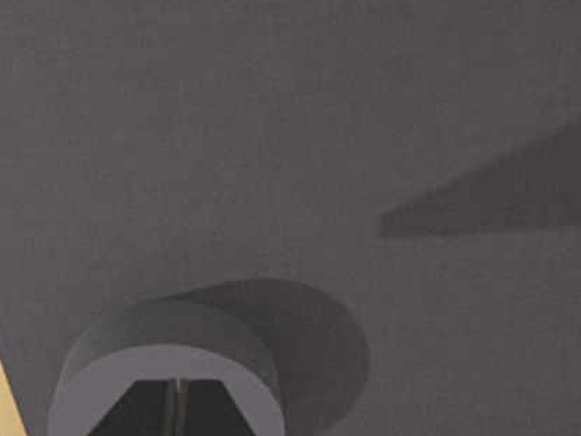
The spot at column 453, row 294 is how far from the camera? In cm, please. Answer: It's about 17.9 centimeters away.
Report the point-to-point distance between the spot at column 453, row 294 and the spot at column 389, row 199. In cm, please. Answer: My estimate is 3.5 centimeters.
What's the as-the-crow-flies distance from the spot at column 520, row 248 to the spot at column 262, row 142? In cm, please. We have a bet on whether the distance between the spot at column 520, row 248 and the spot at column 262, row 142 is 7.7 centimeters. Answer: Roughly 7.3 centimeters.
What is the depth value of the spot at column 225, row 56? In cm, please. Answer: I'd estimate 14.4 centimeters.
